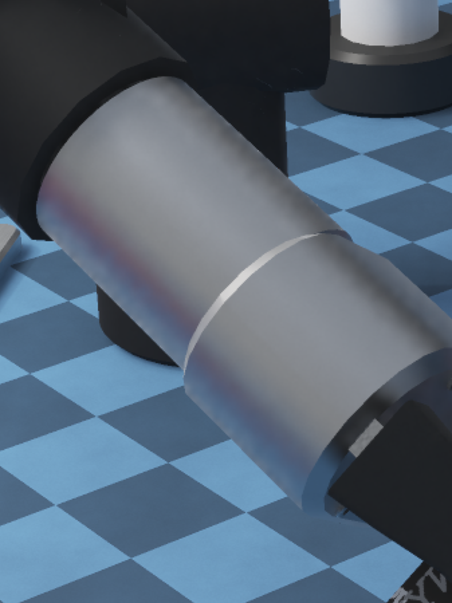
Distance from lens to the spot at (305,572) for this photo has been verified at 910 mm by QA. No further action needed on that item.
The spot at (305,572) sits 910 mm from the camera.
